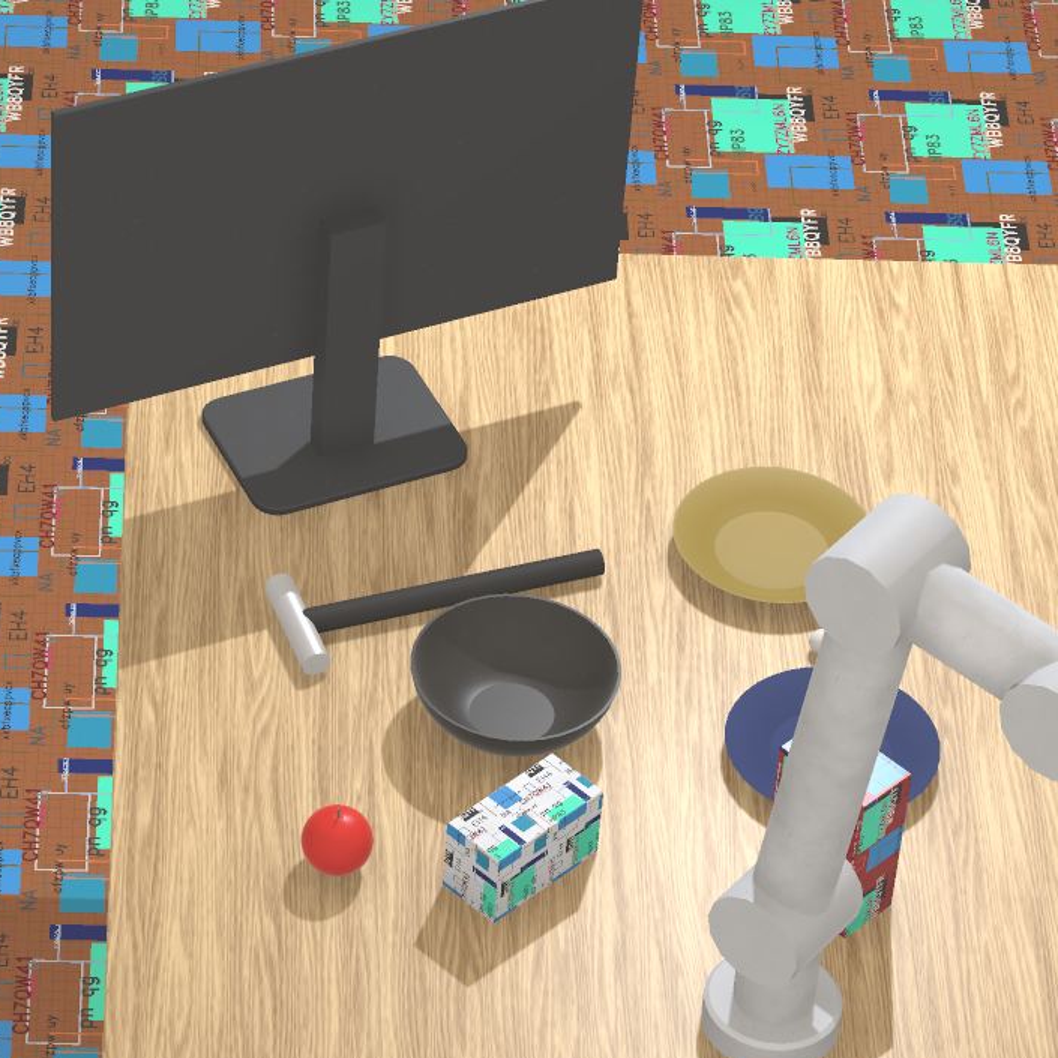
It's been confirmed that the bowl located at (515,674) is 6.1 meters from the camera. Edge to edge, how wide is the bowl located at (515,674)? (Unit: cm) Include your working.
Distance from the camera ≈ 610.0 cm, as given
Edges: (413, 675), (620, 675)
Size in the image = 620 - 413 = 207 px
Focal length ≈ 5140 px
True size = distance from the camera * size in the image / focal length = 610.0 * 207 / 5140 = 24.6 cm
